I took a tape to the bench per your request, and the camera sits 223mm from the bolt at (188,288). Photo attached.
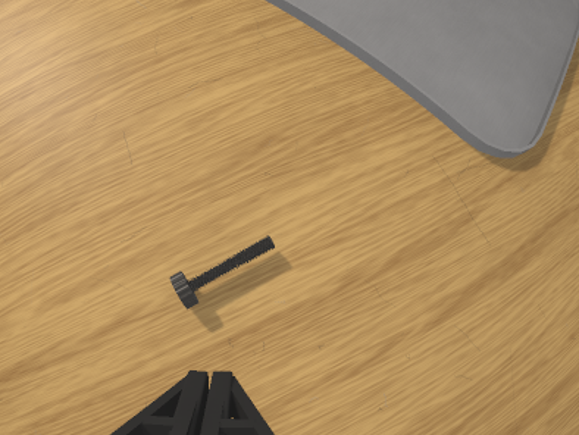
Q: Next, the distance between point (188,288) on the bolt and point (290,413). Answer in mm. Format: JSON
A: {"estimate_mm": 102}
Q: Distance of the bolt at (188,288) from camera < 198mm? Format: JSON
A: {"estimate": false}
